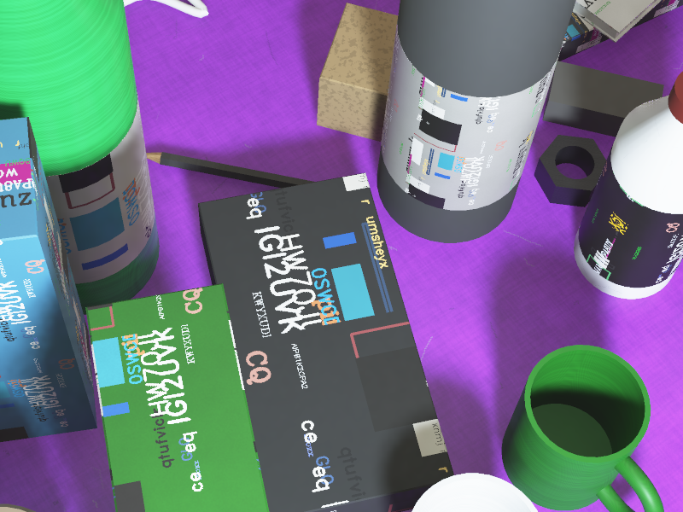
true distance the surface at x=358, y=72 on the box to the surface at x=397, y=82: 9.5 cm.
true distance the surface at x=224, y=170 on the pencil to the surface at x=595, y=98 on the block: 24 cm.
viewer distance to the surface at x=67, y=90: 60.5 cm.
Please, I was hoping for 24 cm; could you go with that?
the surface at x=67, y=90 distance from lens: 60.5 cm.
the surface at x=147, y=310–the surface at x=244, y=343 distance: 19.5 cm.
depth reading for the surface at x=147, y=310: 55.8 cm.
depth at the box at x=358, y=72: 82.2 cm.
